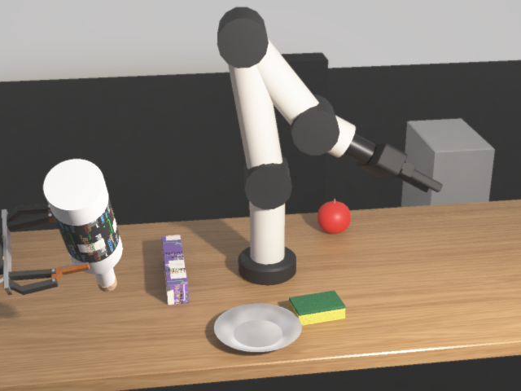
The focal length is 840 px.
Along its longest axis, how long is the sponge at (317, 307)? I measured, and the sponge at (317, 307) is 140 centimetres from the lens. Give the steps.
Depth = 140.0 cm (from the question)
Edge pixels: (293, 312), (342, 303)
Size in the image = √((342 − 293)² + (312 − 303)²) = 50 px
Physical size = depth × size in the image ÷ focal length = 140.0 × 50 ÷ 840 = 8.3 cm
